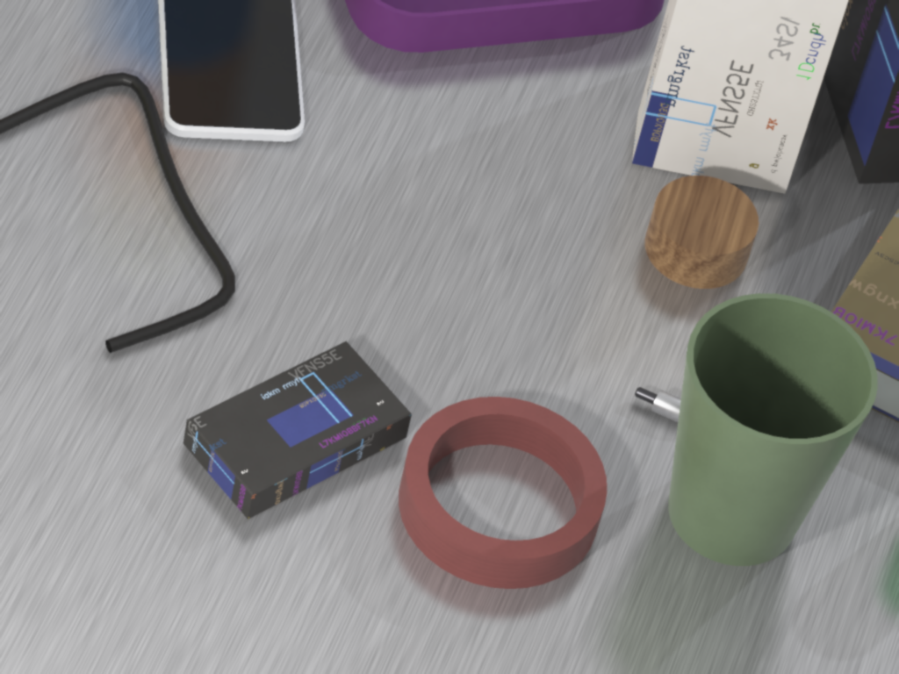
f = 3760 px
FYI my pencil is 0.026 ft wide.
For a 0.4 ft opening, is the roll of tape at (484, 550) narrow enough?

Yes.

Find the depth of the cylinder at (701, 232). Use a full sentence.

Along the camera's viewing axis, the cylinder at (701, 232) is 6.3 ft out.

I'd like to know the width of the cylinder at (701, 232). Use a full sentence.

The cylinder at (701, 232) measures 0.2 ft across.

